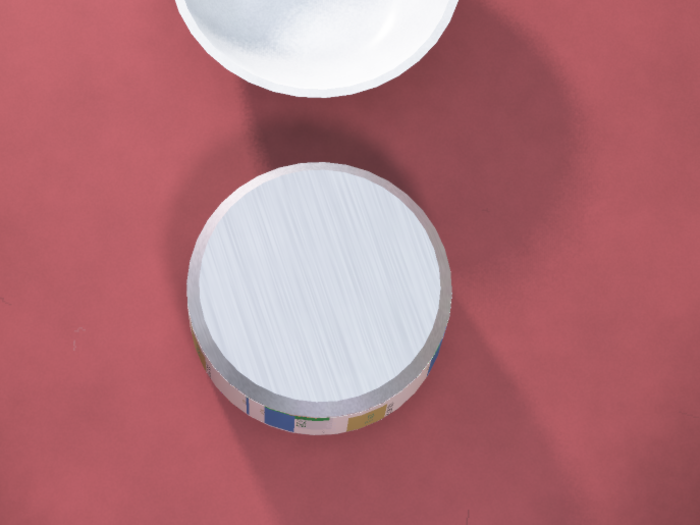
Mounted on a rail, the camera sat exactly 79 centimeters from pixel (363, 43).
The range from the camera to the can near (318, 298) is 73 centimeters.
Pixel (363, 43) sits 79 centimeters from the camera.
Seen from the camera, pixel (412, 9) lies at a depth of 79 centimeters.
